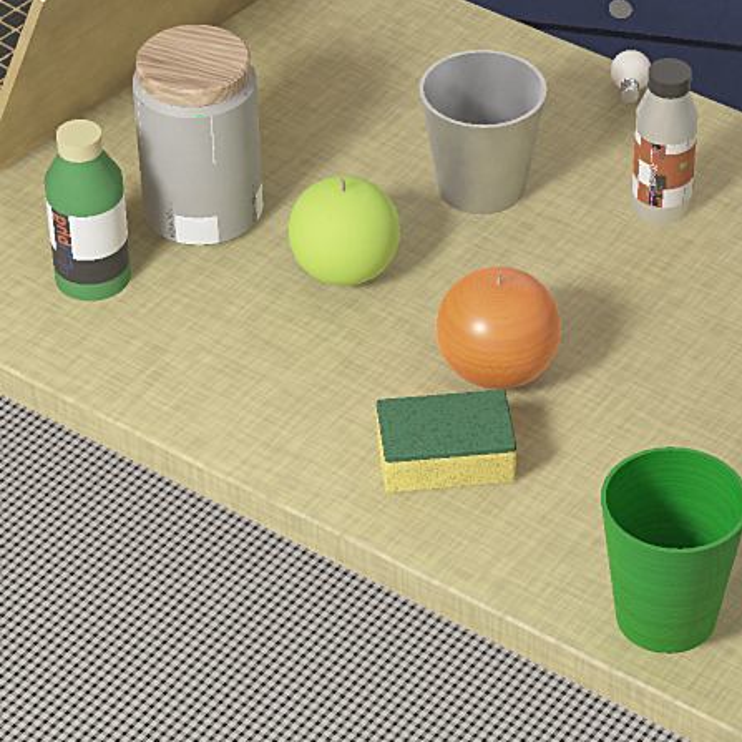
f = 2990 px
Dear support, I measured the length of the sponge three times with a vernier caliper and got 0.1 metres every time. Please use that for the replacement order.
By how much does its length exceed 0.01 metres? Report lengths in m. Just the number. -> 0.09
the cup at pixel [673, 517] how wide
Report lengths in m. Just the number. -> 0.09
